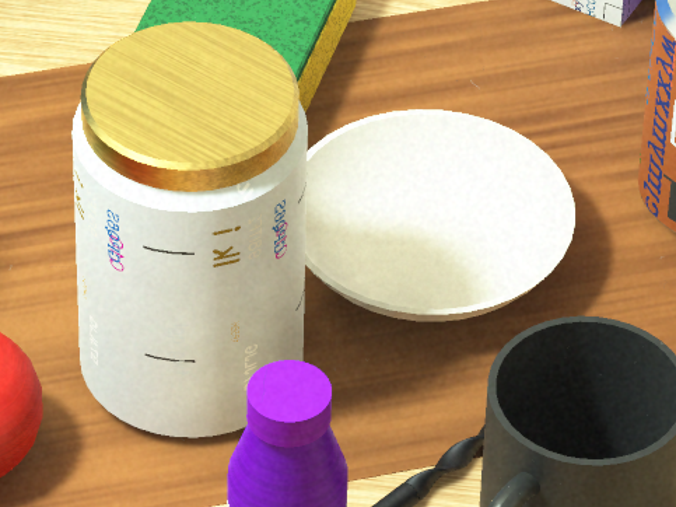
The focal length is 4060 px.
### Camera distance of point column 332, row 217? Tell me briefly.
The depth is 168 cm.

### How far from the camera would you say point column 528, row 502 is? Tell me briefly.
About 149 cm.

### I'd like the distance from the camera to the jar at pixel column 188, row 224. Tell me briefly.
151 cm or so.

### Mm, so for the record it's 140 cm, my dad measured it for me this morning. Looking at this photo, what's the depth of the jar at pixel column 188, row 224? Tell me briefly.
140 cm, going by the figure you gave.

